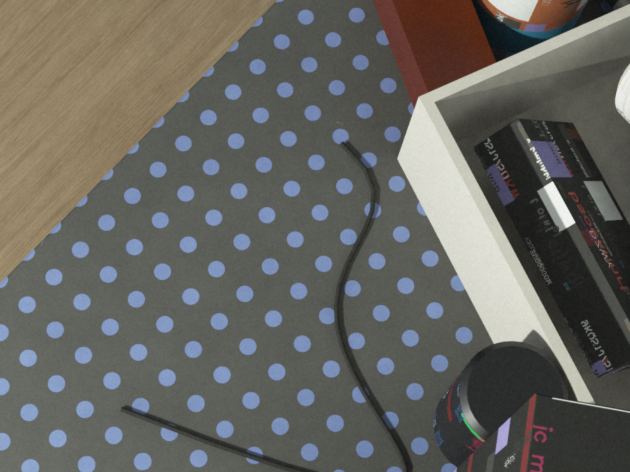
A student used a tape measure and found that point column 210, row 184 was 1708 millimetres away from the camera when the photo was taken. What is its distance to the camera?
1708 millimetres
